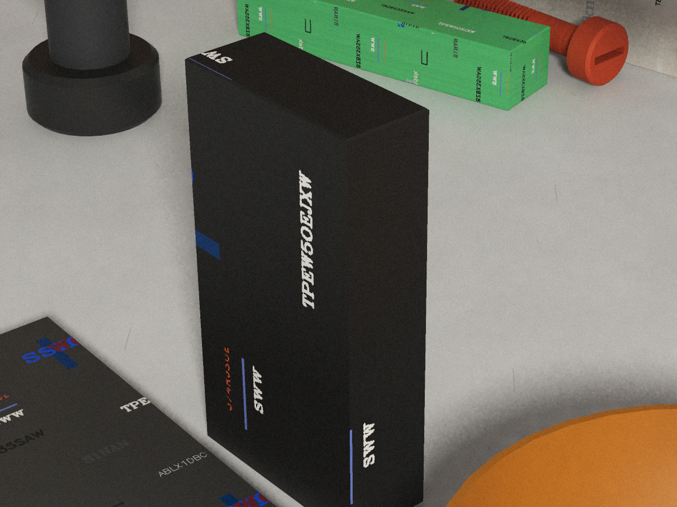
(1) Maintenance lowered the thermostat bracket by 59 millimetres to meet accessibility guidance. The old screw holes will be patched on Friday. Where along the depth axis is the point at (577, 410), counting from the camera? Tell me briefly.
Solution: Estimated at 748 millimetres.
